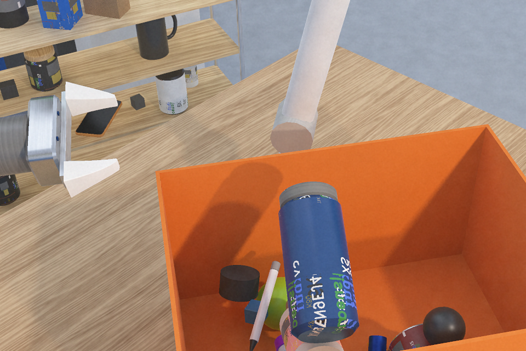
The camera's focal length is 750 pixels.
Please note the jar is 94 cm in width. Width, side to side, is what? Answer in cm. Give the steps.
94 cm can't be right, so I'll go by the picture.
Distance from the camera: about 74.1 cm
Opposite edges: (283, 266), (348, 258)
Size in pixels = sqrt((348 - 283)^2 + (266 - 258)^2) = 65 px
Real size = distance from the camera * size in pixels / focal length = 74.1 * 65 / 750 = 6.4 cm
